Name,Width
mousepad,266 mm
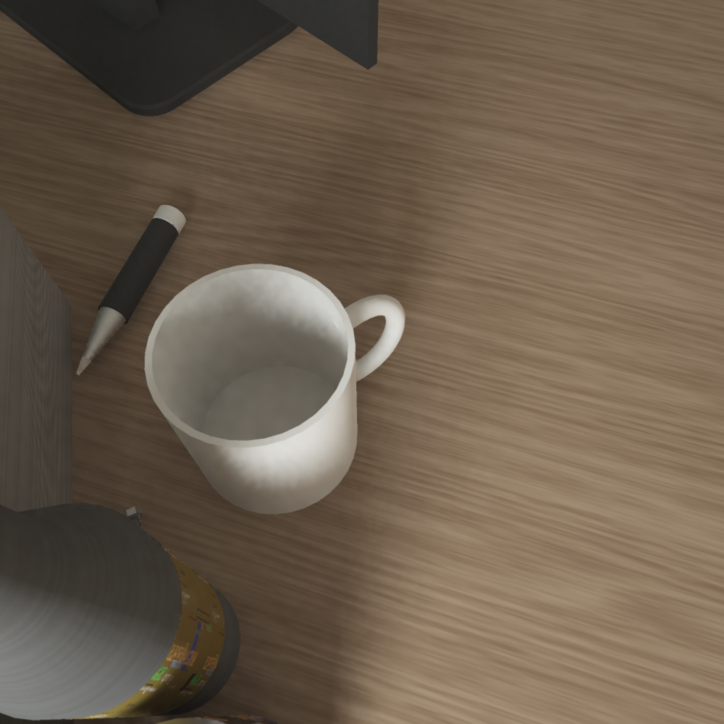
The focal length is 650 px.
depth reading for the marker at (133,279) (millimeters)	392
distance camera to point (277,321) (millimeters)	336
